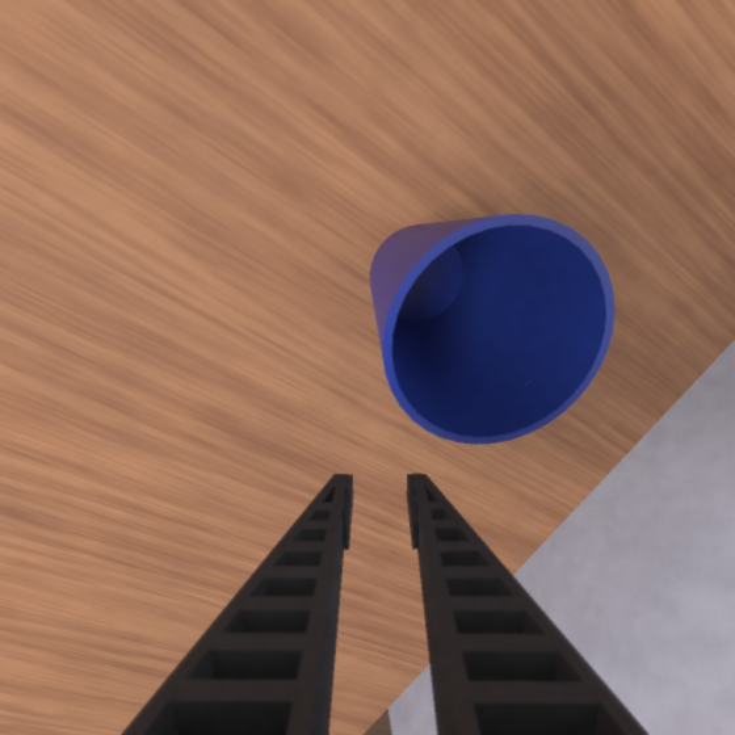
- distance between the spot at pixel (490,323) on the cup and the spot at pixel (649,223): 12.5 centimetres
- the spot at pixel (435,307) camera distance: 24.3 centimetres
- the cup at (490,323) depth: 20.7 centimetres
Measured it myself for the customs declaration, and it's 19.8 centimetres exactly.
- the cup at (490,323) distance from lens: 19.8 centimetres
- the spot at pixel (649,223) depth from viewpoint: 23.5 centimetres
